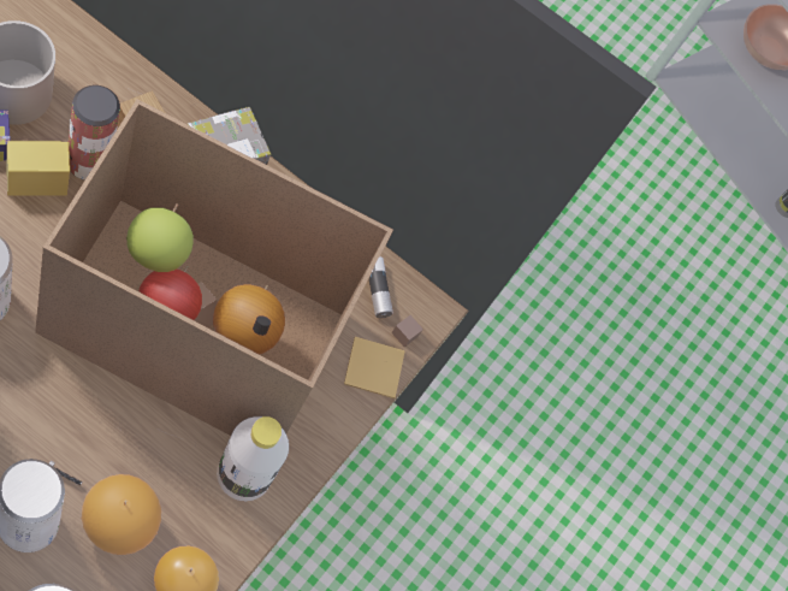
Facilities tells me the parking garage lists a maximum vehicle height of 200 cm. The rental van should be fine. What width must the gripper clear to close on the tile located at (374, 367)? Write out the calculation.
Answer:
Distance from the camera ≈ 173.5 cm
Edge pixels: (349, 361), (400, 374)
Span in pixels = √((400 − 349)² + (374 − 361)²) = 53 px
Focal length ≈ 1510 px
Real span = distance from the camera × span in pixels / focal length = 173.5 × 53 / 1510 = 6.1 cm
